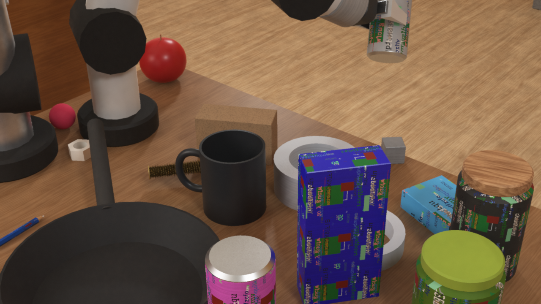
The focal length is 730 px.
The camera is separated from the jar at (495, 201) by 75.7 centimeters.
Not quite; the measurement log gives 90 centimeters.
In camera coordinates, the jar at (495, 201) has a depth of 90 centimeters.
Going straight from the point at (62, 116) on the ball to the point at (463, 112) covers 223.2 centimeters.
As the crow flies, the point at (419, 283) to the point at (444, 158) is 206.7 centimeters.
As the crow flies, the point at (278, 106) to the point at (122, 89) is 30.9 centimeters.
